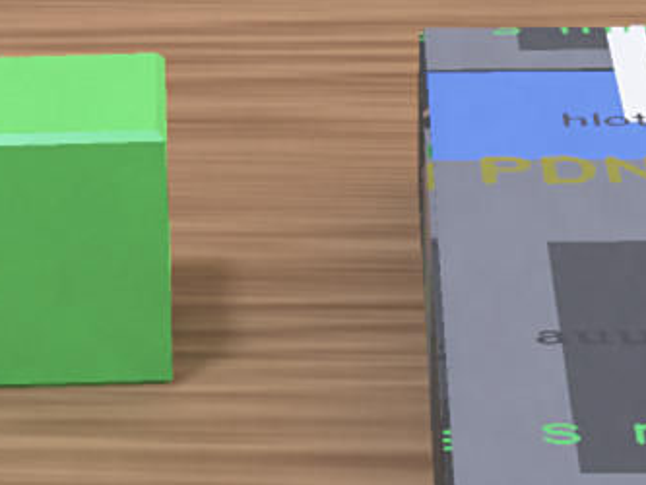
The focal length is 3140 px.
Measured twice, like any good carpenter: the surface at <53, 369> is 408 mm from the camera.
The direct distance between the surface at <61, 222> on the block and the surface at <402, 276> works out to 62 mm.
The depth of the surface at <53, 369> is 408 mm.
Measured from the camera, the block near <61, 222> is 400 mm away.
